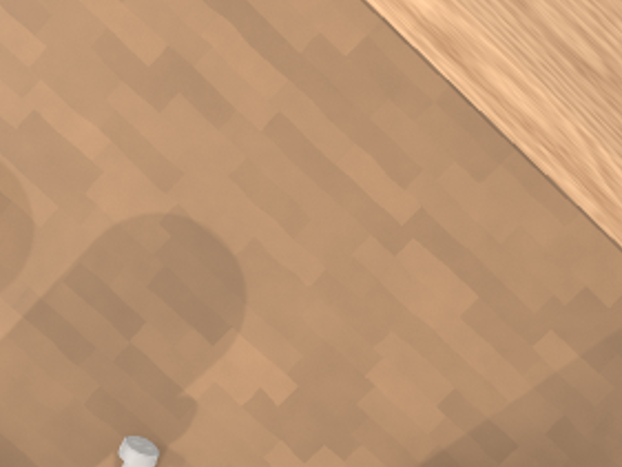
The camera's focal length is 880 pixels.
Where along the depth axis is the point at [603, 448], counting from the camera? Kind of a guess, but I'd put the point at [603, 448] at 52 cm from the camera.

I'd estimate 46 cm.

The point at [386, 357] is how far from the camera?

About 44 cm from the camera.

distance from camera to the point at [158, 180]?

That's 42 cm.

